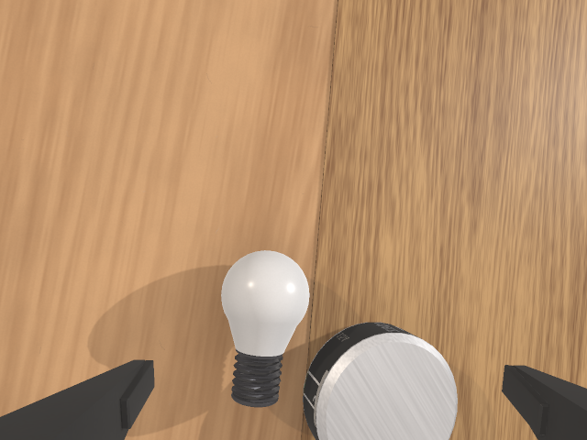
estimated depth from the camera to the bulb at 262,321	21.6 cm
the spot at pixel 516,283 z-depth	30.2 cm
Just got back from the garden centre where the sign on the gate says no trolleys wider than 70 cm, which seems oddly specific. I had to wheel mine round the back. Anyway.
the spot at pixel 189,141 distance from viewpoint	25 cm
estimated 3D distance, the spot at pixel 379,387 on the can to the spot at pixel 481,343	9.7 cm
